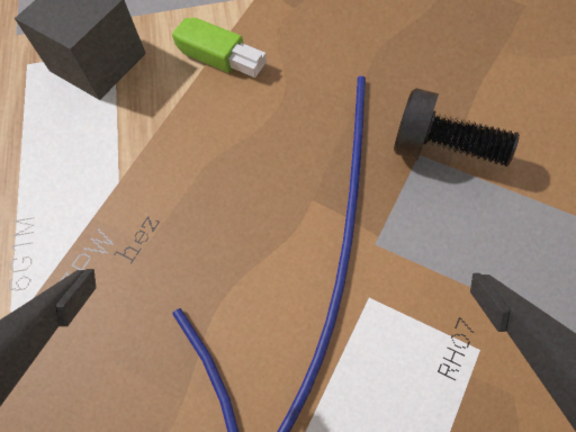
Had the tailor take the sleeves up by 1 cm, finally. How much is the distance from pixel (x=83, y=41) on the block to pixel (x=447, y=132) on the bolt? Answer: 17 cm.
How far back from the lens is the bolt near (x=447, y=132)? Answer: 23.2 cm.
